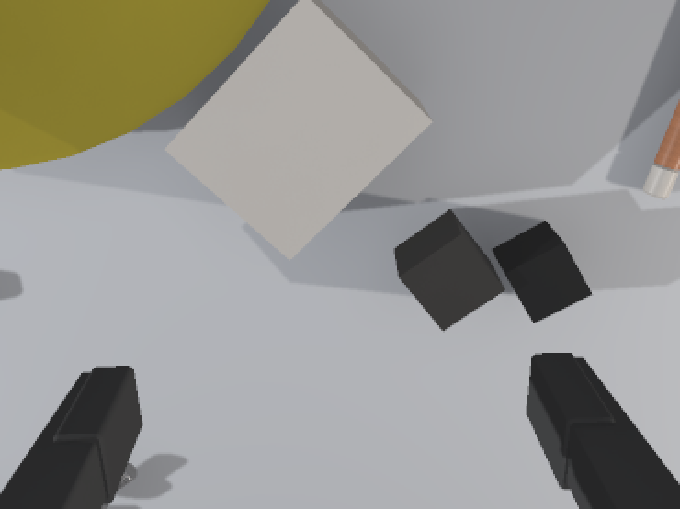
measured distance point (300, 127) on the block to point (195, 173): 3.7cm
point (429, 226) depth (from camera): 25.8cm
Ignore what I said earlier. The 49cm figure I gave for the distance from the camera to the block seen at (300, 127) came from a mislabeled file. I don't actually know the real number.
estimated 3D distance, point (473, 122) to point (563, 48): 4.1cm
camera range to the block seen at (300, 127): 20.2cm
